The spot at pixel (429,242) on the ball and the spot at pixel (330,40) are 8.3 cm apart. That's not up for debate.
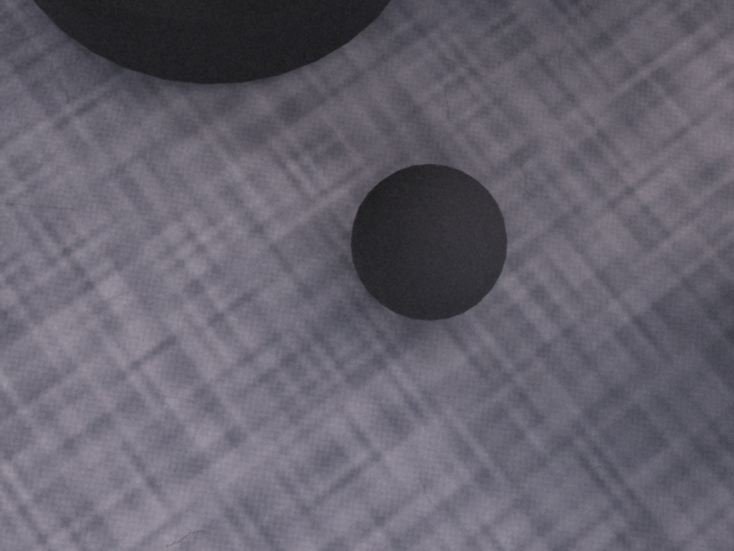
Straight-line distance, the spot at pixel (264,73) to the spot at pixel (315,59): 1.7 cm.
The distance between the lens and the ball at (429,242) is 26.2 cm.
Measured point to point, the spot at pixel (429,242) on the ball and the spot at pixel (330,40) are 8.3 cm apart.
